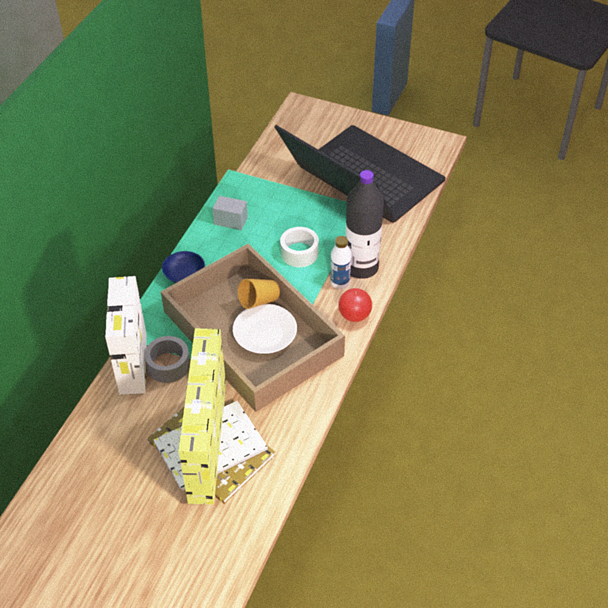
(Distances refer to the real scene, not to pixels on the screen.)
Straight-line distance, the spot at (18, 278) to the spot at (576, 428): 1.79 m.
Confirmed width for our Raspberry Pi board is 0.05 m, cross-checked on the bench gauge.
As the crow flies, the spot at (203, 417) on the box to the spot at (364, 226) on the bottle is 0.67 m.
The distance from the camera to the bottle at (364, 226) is 2.42 m.
